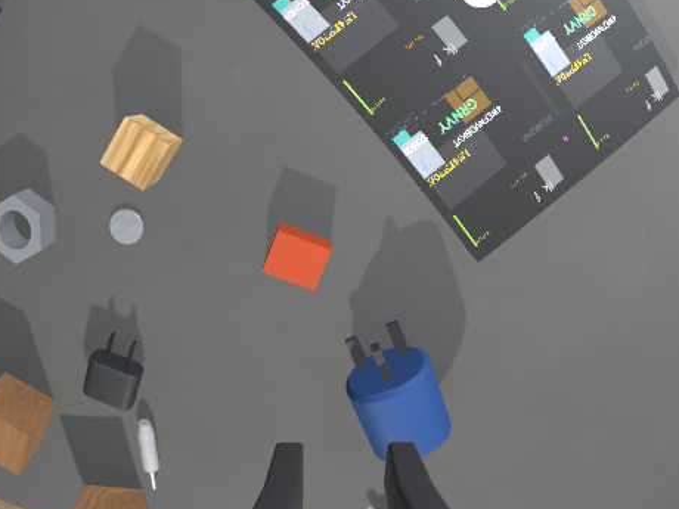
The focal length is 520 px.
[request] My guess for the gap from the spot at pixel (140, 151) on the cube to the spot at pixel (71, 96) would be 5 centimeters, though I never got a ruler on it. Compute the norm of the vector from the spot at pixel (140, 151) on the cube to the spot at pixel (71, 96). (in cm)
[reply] 5.7 centimetres
